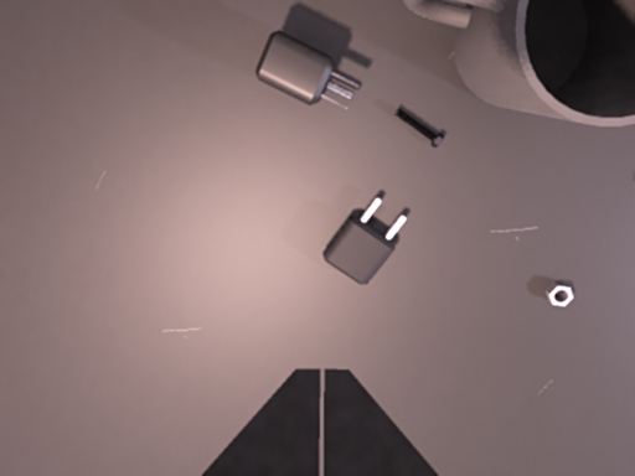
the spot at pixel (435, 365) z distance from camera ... 340 millimetres
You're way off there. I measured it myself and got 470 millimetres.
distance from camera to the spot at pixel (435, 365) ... 470 millimetres
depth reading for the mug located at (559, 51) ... 373 millimetres
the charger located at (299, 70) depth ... 351 millimetres
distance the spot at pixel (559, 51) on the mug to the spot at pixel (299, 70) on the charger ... 199 millimetres
